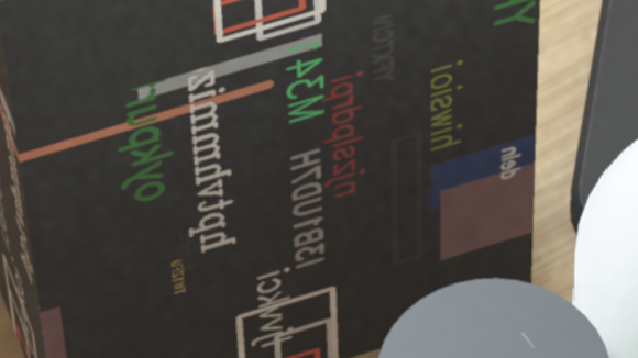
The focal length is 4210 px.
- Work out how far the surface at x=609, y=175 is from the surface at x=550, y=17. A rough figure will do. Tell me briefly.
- My estimate is 16 cm.
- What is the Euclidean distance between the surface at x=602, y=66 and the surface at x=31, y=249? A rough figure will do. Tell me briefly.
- Straight line: 13 cm.
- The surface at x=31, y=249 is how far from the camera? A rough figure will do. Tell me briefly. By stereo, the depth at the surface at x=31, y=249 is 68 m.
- About 68 cm, going by the photo. Is 68 m a typo?
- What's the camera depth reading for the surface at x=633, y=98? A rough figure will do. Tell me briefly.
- It's roughly 76 cm from the lens.
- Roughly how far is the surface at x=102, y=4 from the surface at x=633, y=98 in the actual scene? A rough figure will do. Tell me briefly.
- That's roughly 15 cm.
